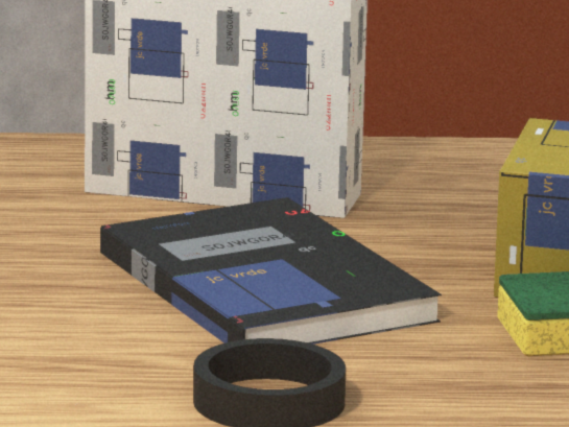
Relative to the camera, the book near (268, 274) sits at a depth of 2.3 m.
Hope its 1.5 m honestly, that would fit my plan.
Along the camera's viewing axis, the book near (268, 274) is 2.3 m out.
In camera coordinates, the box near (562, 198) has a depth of 2.3 m.
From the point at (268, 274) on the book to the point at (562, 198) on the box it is 0.2 m.
